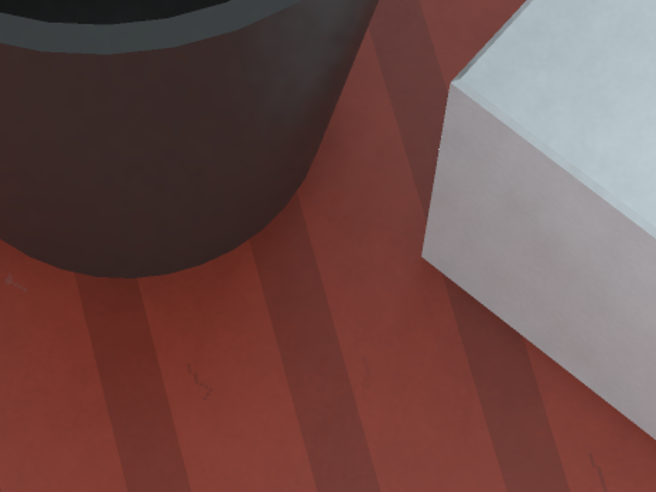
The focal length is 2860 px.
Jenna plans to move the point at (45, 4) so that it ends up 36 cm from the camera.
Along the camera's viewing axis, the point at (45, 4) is 34.5 cm out.
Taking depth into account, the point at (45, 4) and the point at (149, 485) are 6.1 cm apart.
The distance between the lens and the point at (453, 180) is 31.4 cm.
